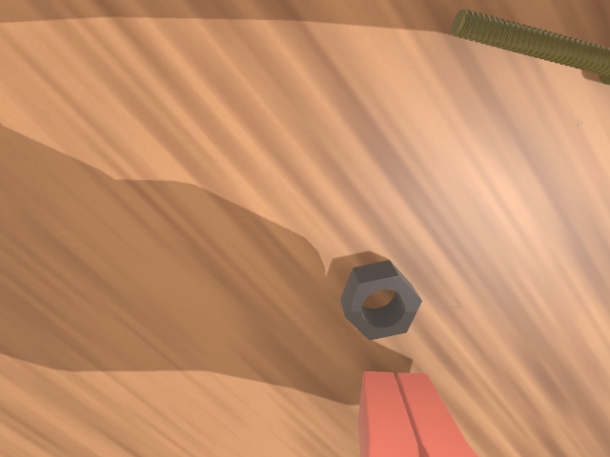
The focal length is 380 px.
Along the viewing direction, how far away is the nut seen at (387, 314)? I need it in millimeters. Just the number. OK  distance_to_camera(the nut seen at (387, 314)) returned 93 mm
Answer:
93
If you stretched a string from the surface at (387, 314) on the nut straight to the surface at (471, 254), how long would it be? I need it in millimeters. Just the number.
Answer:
25
